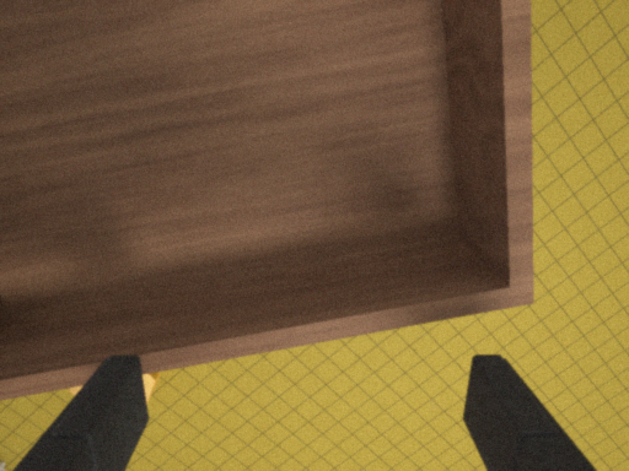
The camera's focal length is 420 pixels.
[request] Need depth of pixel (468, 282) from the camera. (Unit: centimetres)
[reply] Approx. 14.3 cm.
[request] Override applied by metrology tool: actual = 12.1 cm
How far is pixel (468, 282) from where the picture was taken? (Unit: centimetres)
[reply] 12.1 cm.
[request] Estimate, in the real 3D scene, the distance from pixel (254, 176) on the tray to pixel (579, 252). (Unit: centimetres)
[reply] Approx. 12.3 cm.
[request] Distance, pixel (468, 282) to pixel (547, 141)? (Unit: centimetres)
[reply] Approx. 6.1 cm.
